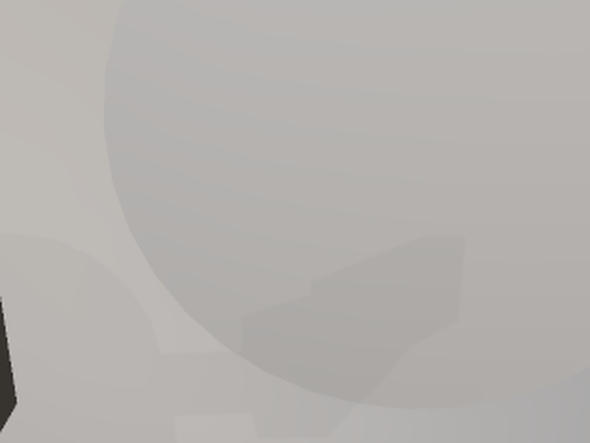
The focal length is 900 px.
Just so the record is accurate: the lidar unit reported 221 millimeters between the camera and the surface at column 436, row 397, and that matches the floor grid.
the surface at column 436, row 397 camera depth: 221 millimeters.
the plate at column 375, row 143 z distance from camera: 193 millimeters.
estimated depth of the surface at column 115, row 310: 209 millimeters.
